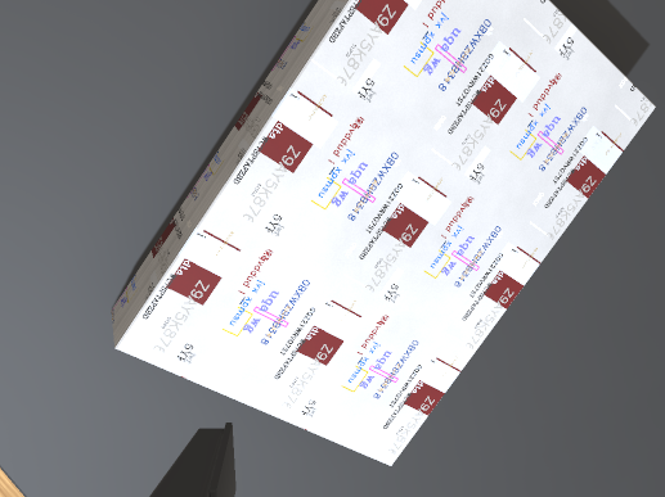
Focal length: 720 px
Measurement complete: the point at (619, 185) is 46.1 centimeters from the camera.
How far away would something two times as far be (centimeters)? 92.2 centimeters
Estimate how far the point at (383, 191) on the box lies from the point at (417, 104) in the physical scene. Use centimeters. 4.6 centimeters
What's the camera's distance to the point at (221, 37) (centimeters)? 35 centimeters
